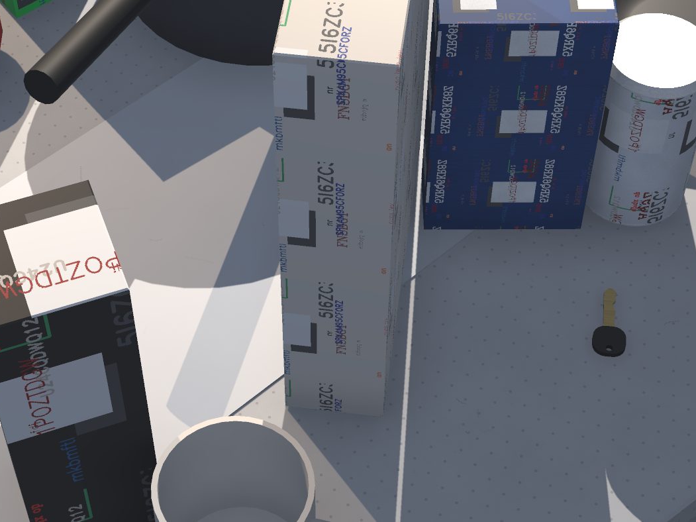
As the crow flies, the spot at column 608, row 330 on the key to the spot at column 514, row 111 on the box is 141 millimeters.
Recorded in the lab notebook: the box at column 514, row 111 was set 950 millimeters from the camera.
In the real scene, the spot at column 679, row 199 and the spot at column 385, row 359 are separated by 237 millimeters, point to point.
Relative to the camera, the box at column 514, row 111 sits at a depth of 950 millimeters.
